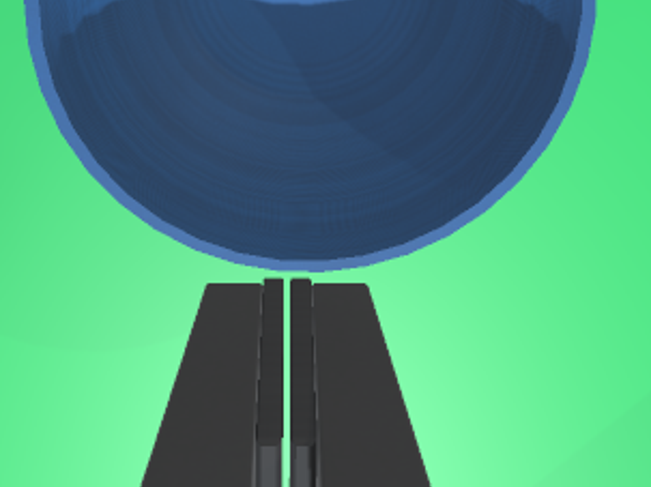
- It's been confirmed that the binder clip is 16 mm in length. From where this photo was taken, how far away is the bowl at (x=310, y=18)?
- 232 mm
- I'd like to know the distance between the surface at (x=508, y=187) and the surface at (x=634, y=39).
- 68 mm
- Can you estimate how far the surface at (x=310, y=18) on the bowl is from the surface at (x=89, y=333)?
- 119 mm
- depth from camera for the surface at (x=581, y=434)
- 310 mm
